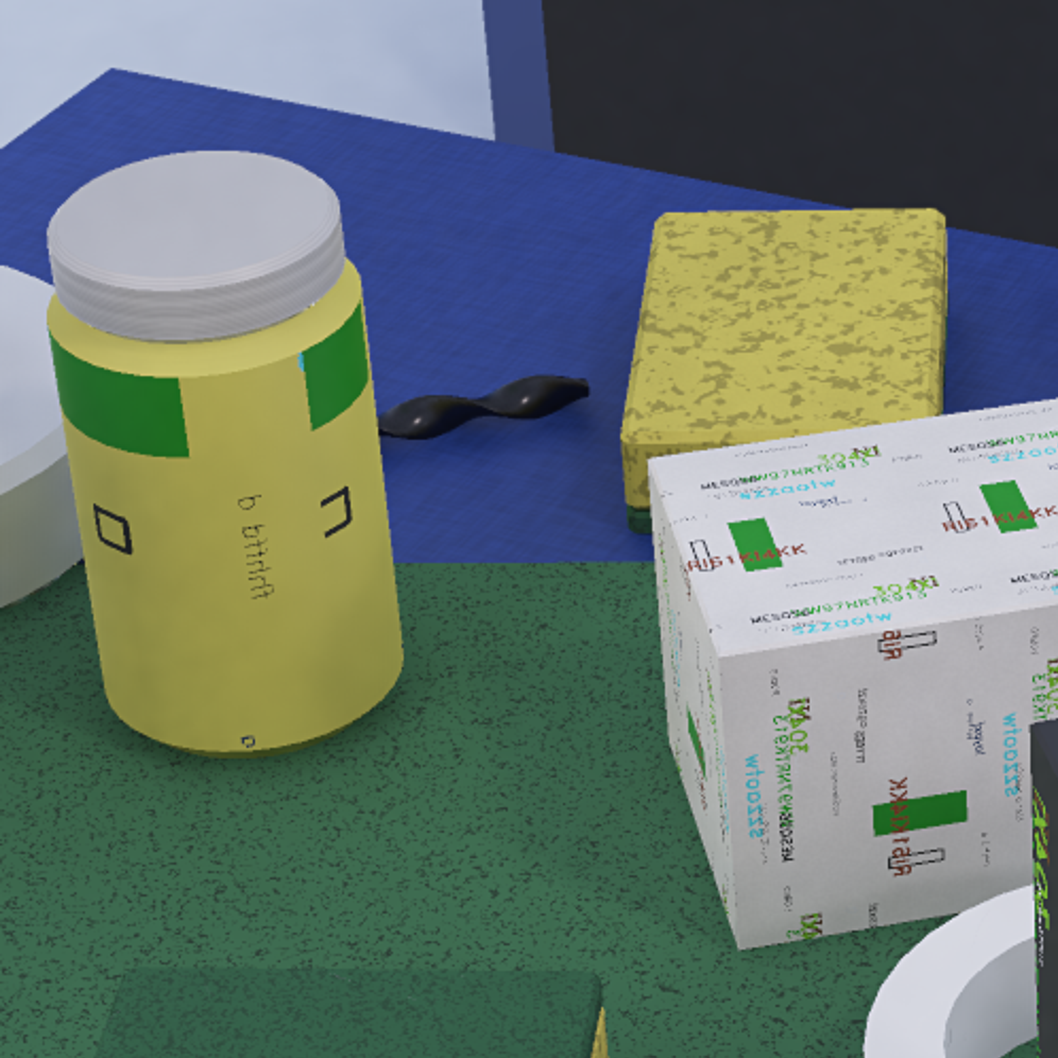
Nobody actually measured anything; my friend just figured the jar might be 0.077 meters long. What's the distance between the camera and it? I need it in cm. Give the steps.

Actual size: about 12.5 cm
Endpoints: (185, 154), (260, 757)
Apparent size = sqrt((260 - 185)^2 + (757 - 154)^2) = 608 px
Focal length: about 4520 px
Depth = focal length * actual size / apparent size = 4520 * 12.5 / 608 = 92.9 cm
